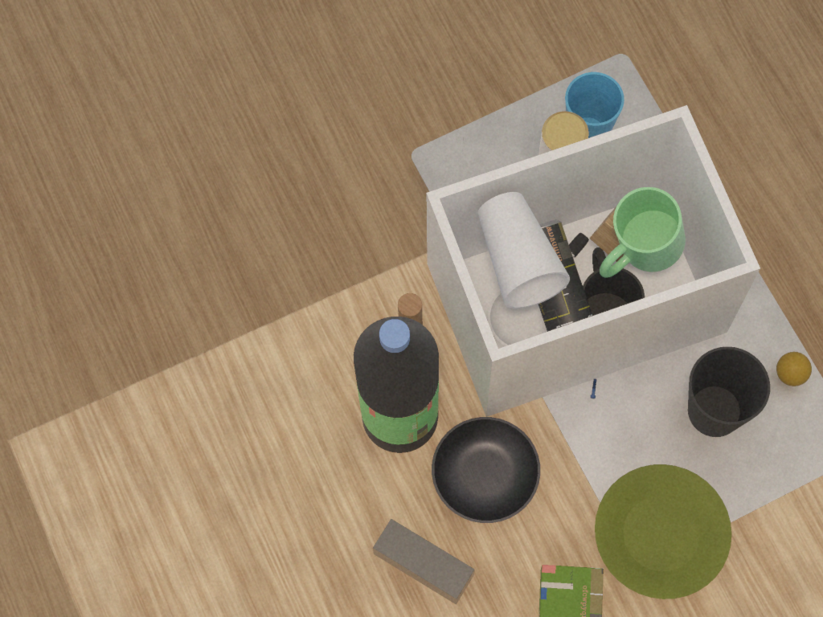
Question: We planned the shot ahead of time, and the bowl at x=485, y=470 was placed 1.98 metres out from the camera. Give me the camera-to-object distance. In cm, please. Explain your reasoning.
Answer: Distance ~ 198.0 cm (your figure)
So the depth is 198.0 cm.
